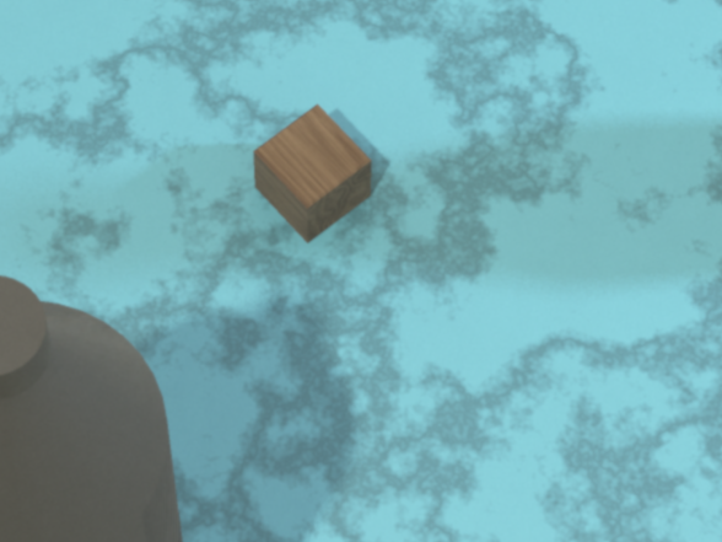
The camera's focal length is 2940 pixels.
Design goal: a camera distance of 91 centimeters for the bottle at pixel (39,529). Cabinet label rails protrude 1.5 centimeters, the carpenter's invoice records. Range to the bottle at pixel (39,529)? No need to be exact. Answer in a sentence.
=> The bottle at pixel (39,529) is at a depth of 84 centimeters.
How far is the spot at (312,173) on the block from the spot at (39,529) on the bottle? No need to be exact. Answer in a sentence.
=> The vector from the spot at (312,173) on the block to the spot at (39,529) on the bottle has a length of 32 centimeters.
